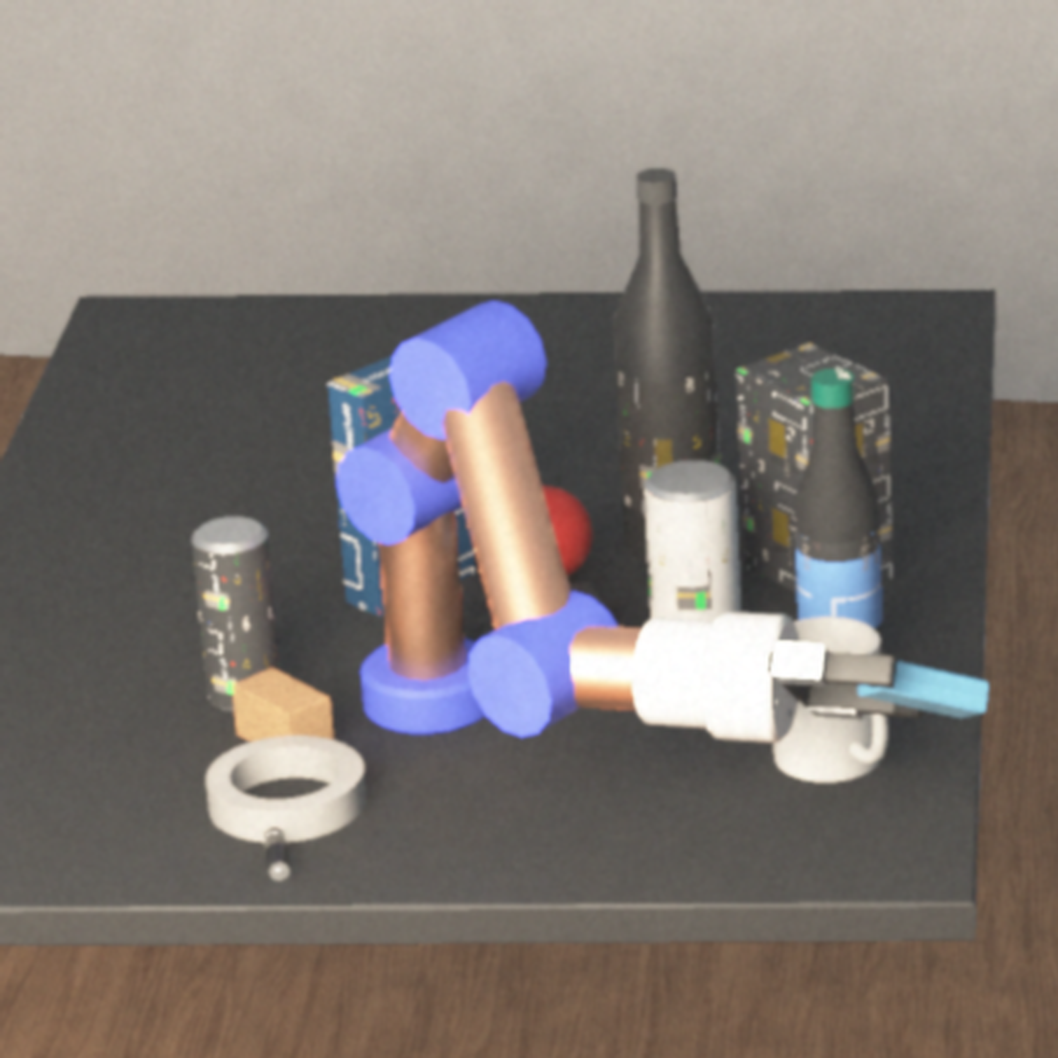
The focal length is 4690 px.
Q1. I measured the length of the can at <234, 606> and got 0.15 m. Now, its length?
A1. Based on your figure, 0.15 m.

